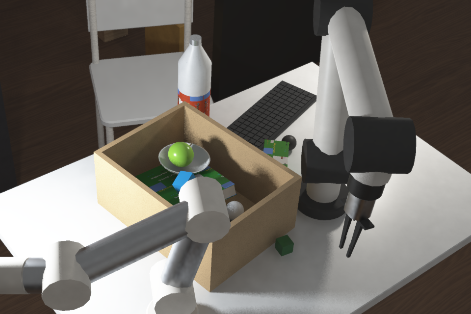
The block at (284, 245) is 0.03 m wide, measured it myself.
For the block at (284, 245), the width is 0.03 m.
